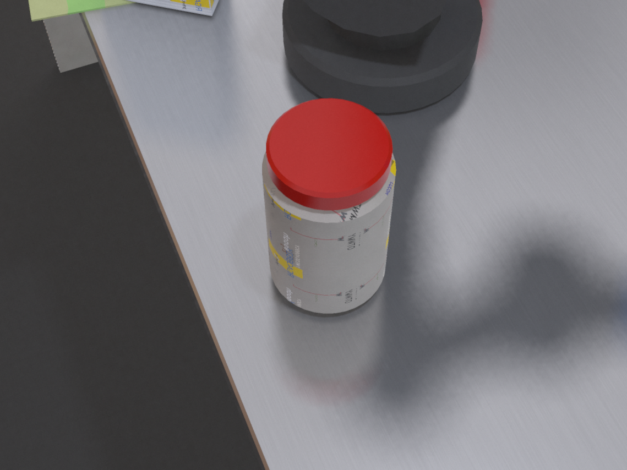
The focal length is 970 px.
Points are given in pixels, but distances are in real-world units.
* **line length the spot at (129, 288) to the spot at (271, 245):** 915 mm
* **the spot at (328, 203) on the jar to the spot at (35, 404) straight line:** 962 mm
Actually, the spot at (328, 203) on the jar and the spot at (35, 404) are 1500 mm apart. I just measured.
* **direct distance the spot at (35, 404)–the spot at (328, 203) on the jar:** 1500 mm
